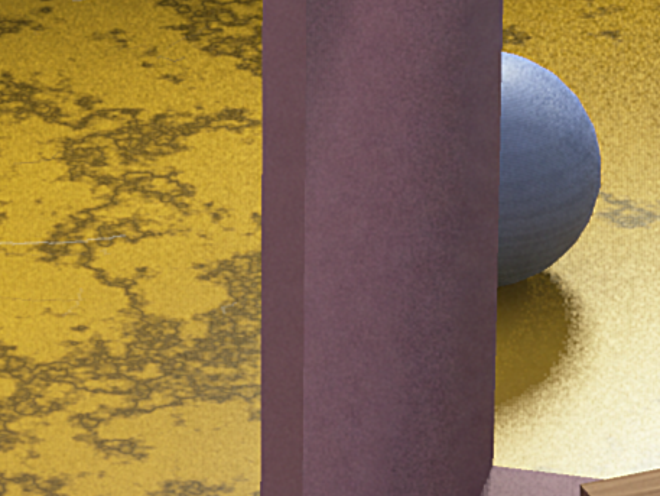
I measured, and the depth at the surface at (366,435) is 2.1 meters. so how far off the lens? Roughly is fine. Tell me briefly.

The range from the camera to the surface at (366,435) is 2.1 meters.

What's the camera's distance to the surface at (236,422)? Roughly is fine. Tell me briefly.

The camera is separated from the surface at (236,422) by 2.4 meters.

